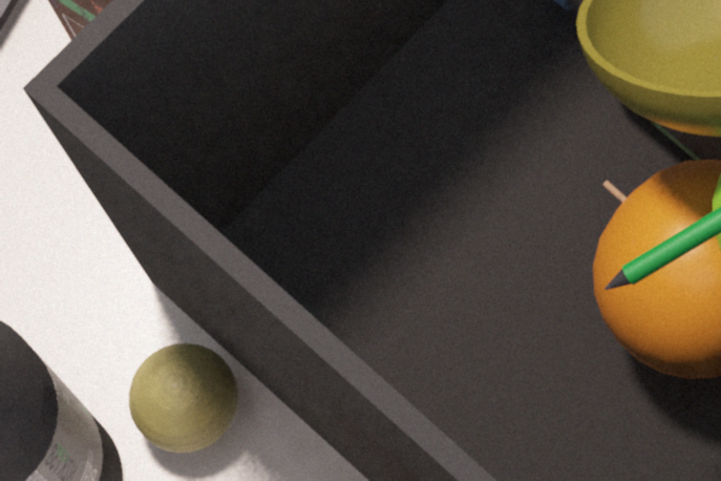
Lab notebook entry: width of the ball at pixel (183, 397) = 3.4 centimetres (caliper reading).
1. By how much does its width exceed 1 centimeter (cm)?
2.4 centimeters.
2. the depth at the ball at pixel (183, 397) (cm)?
80.8 centimeters.
